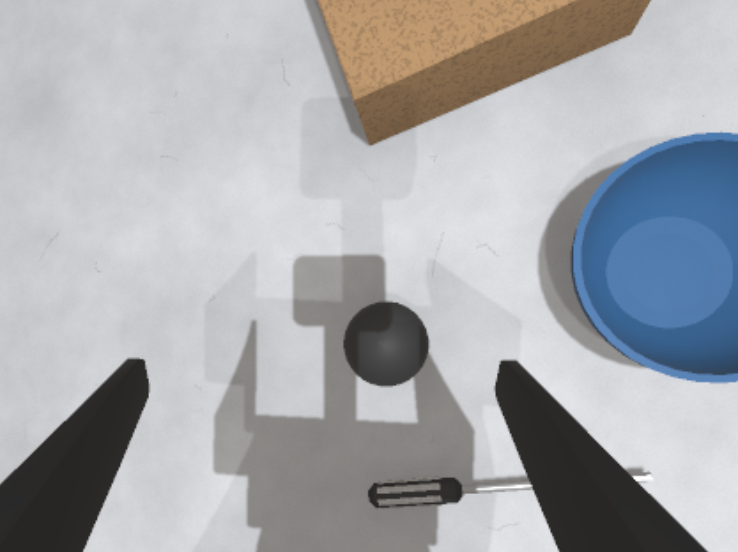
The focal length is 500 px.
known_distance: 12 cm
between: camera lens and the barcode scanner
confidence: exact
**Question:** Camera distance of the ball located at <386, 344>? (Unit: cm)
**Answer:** 21.2 cm.

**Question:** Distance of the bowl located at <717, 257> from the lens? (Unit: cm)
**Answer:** 23.3 cm.

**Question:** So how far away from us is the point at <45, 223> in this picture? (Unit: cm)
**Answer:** 29.4 cm.

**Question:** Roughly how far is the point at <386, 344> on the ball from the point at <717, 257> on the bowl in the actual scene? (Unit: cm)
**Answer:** 15.1 cm.

